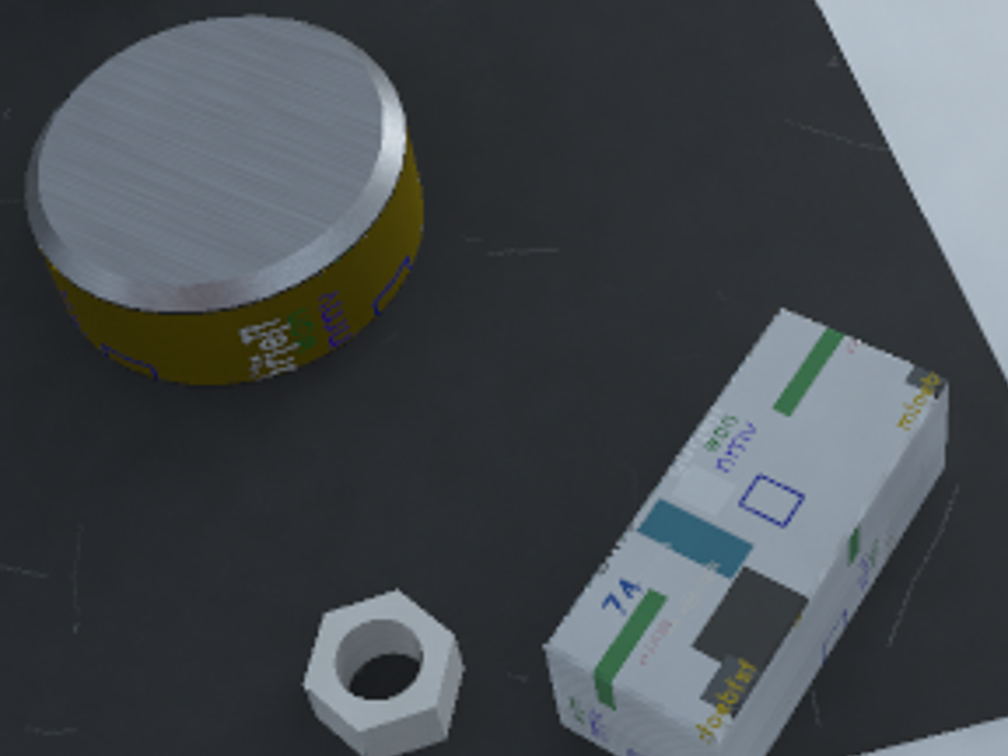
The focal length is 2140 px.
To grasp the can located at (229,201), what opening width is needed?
about 8.1 cm
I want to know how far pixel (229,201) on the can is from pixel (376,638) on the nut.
about 9.8 cm
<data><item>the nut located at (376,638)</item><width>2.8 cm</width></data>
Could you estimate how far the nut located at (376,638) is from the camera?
about 41.2 cm
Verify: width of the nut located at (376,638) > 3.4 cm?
no
